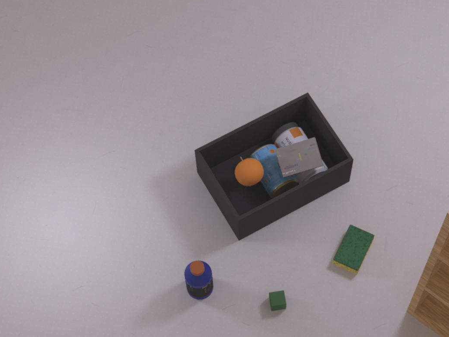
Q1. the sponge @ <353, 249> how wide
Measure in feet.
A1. Roughly 0.2 ft

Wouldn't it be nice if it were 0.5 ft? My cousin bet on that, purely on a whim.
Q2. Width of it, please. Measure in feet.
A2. Roughly 0.2 ft

